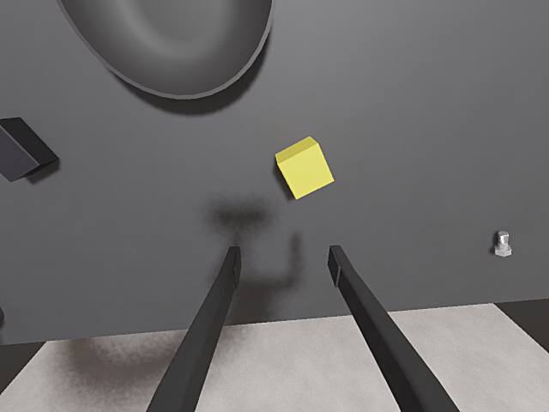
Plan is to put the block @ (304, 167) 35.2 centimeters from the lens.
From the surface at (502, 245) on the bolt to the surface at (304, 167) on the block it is 30.5 centimeters.
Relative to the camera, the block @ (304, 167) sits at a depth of 20.7 centimeters.
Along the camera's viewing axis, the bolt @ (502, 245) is 30 centimeters out.
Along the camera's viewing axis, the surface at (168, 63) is 19.2 centimeters out.
